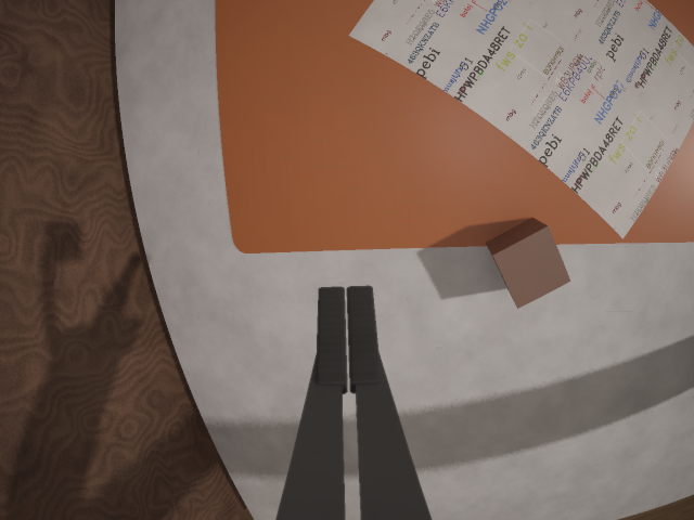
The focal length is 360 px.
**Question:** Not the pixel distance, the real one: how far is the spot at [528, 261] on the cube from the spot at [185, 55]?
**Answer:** 37.7 cm

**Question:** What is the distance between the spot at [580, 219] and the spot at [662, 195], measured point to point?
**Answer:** 9.1 cm

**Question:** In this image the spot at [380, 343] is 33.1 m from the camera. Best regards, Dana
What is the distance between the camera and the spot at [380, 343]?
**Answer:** About 33.1 cm, going by the photo. Is 33.1 m a typo?

